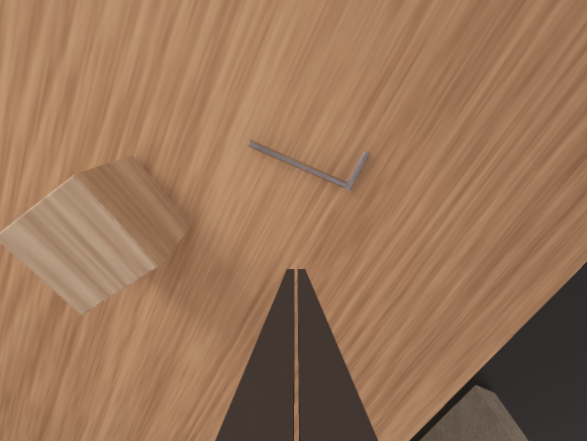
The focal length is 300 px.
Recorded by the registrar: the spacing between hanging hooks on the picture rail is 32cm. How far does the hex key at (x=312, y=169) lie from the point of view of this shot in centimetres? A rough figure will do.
17cm
